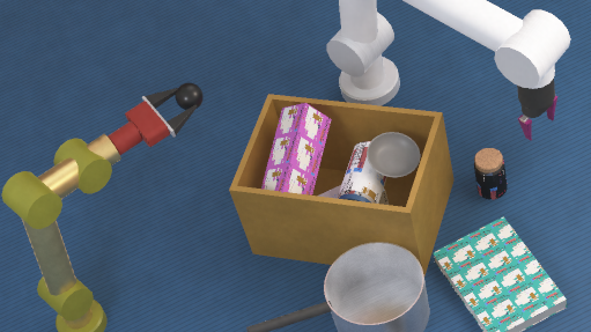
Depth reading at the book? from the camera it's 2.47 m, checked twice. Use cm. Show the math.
Distance from the camera = 247.0 cm (from the question)
Answer: 247.0 cm
